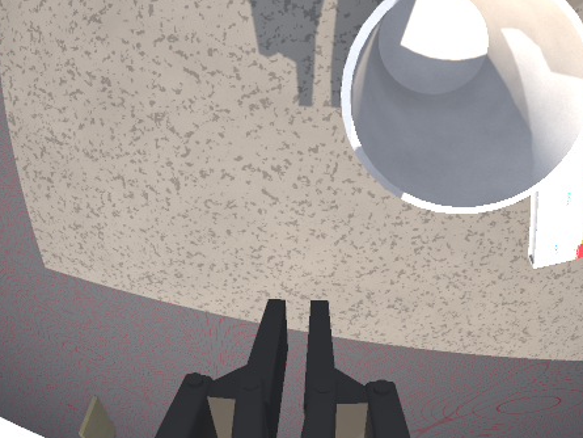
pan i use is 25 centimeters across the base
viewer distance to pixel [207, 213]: 28 centimeters.
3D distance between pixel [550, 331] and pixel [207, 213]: 31 centimeters.
